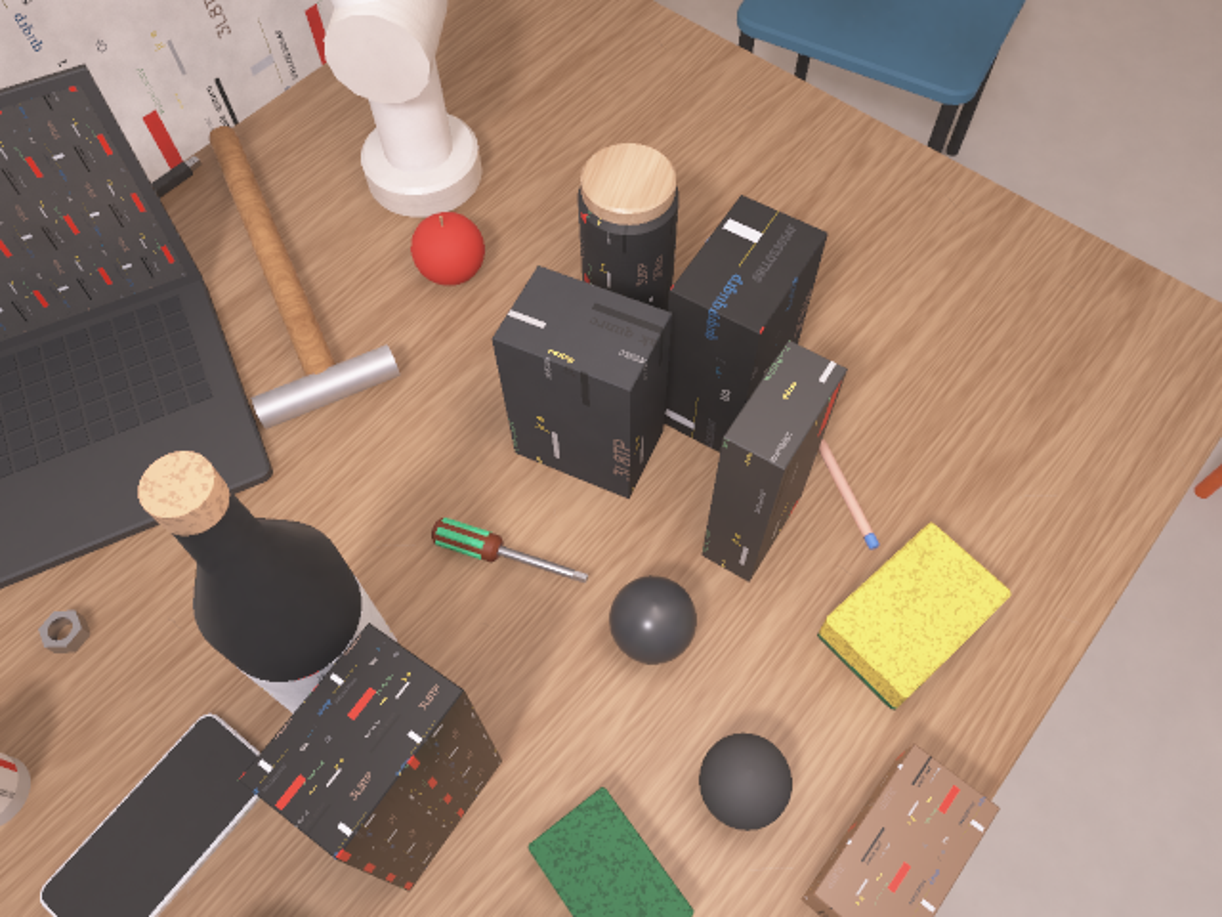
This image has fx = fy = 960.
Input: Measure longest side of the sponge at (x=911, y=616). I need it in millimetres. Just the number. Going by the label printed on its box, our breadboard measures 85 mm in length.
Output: 113
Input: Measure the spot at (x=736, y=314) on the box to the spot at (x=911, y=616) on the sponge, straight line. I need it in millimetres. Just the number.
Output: 230
